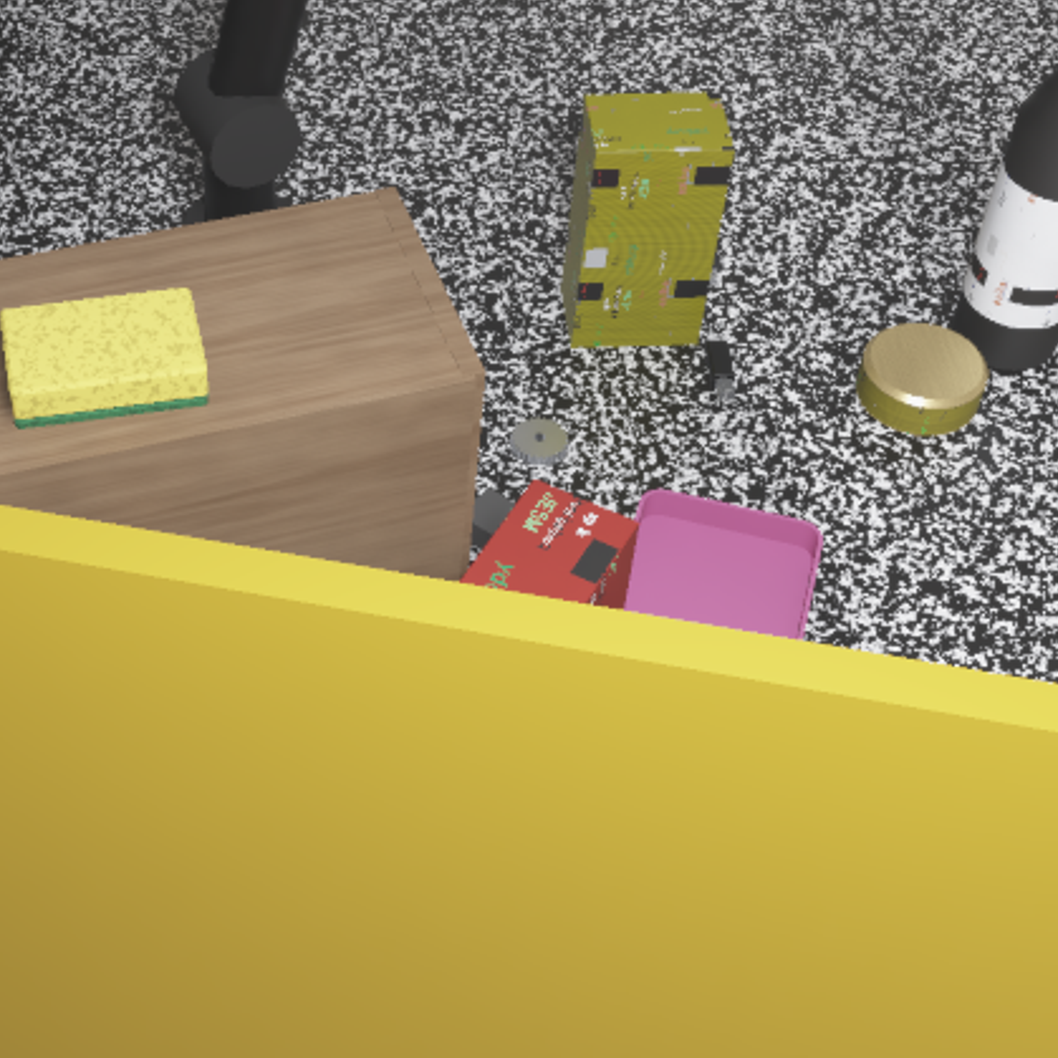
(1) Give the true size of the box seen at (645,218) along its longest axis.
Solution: 0.6 ft
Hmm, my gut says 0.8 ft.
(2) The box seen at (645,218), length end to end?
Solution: 0.6 ft
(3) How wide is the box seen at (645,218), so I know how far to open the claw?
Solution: 0.3 ft
